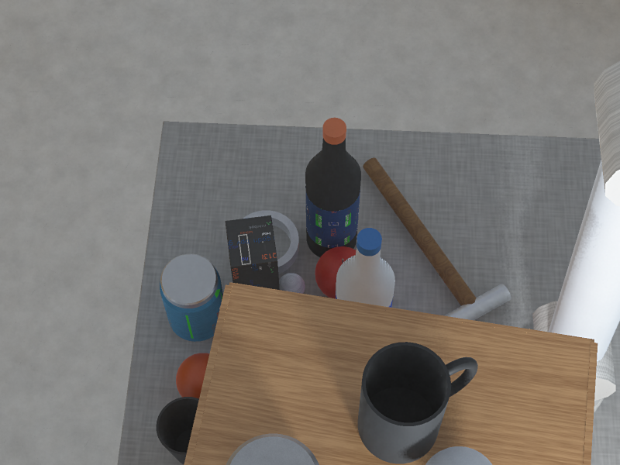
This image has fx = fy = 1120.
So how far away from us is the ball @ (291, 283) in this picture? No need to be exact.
1.61 metres.

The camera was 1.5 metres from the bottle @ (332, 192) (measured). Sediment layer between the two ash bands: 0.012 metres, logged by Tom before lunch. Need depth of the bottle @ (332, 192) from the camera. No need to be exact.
1.5 metres.

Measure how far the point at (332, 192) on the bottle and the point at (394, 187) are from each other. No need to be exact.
0.22 metres.

